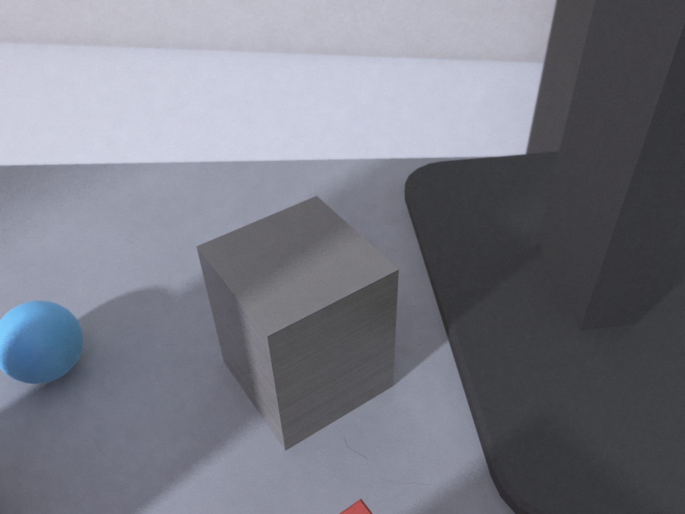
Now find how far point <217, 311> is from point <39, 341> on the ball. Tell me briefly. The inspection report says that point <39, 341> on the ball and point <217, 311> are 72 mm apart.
Straight line: 72 mm.
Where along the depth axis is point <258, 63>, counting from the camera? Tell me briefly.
The depth is 2622 mm.
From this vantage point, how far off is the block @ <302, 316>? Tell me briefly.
It's 204 mm away.
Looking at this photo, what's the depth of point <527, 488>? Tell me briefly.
219 mm.
